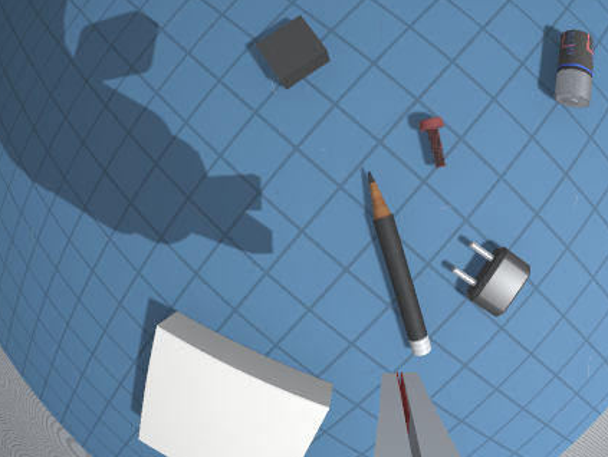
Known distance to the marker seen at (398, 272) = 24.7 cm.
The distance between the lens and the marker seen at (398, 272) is 24.7 cm.
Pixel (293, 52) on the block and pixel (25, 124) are 35.4 cm apart.
